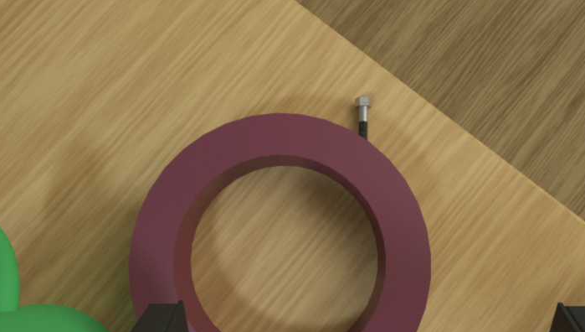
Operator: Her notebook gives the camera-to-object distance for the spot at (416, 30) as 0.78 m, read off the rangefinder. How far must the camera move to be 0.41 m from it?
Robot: 0.37 m.
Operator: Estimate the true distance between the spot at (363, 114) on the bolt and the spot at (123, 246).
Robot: 0.093 m.
